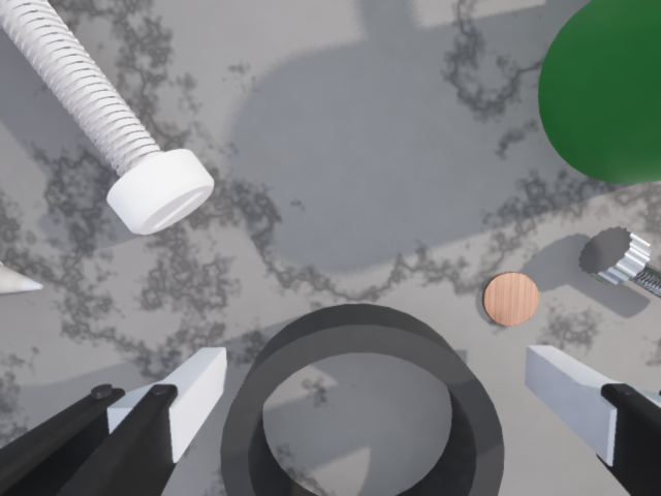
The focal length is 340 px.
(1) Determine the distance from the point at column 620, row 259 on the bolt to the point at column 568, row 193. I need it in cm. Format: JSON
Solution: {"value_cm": 2.9}
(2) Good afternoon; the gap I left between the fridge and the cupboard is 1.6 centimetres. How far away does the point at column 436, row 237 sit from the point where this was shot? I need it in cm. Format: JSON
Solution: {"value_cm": 12.9}
